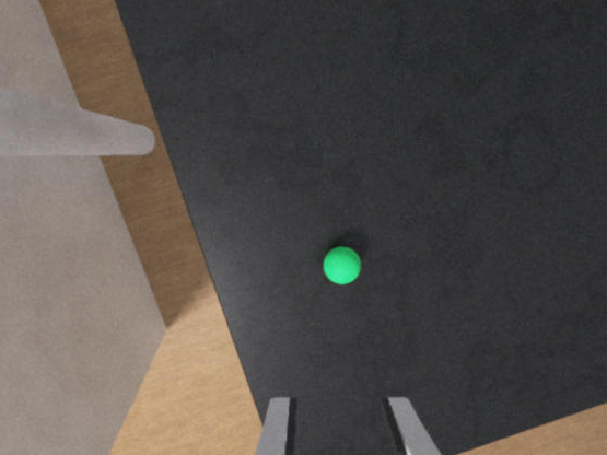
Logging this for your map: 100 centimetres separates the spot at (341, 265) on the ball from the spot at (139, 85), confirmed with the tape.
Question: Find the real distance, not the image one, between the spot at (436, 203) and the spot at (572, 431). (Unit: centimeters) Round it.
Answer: It comes to 170 centimetres.

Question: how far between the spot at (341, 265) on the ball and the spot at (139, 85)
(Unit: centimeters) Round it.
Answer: Straight line: 100 centimetres.

